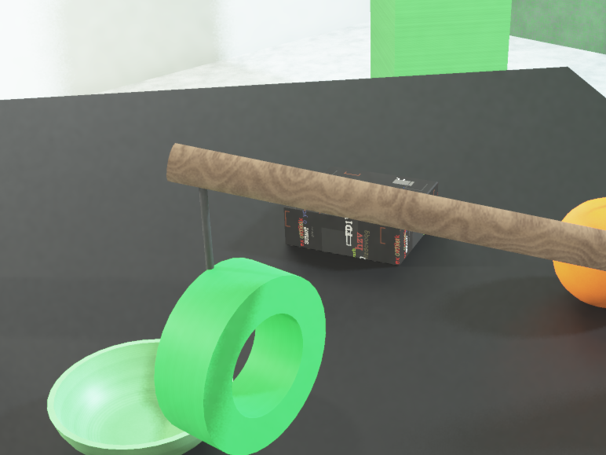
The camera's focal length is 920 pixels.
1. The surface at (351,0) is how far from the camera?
It's 3.762 m away.
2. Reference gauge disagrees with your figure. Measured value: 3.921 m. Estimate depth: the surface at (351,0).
3.921 m from the camera.
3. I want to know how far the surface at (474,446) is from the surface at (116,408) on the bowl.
It comes to 0.185 m.
